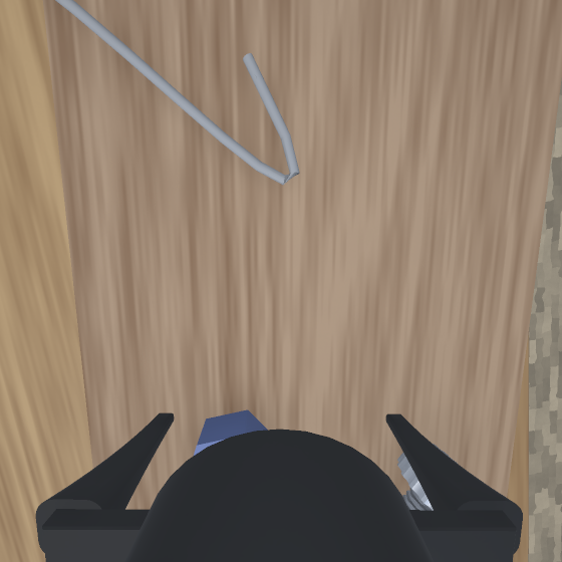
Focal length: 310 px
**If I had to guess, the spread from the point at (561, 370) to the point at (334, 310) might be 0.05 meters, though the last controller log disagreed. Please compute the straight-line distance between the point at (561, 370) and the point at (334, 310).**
1.104 meters.

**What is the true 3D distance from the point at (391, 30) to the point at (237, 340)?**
0.157 meters.

